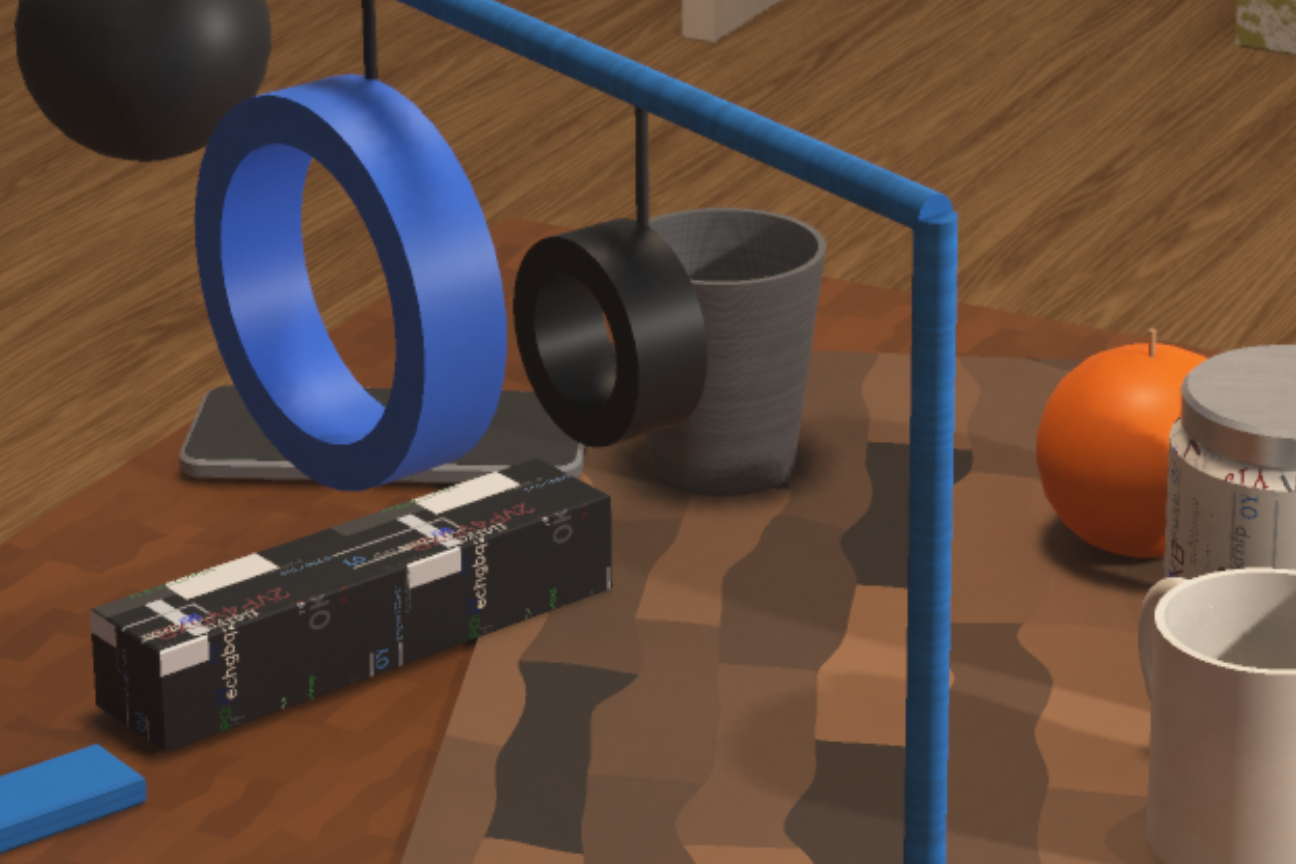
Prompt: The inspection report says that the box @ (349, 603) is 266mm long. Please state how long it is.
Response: 266mm

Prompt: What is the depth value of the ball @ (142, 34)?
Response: 1470mm

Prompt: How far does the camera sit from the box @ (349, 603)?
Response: 1991mm

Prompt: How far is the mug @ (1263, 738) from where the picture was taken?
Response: 1810mm

